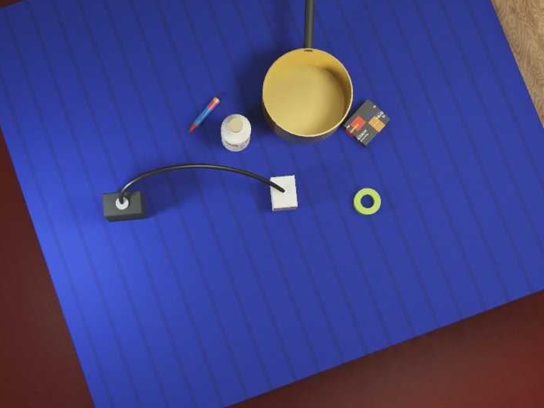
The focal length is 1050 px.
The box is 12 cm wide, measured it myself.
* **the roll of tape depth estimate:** 318 cm
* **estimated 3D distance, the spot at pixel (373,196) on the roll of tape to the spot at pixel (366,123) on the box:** 22 cm
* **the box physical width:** 12 cm
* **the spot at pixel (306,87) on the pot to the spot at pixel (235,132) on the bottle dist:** 33 cm
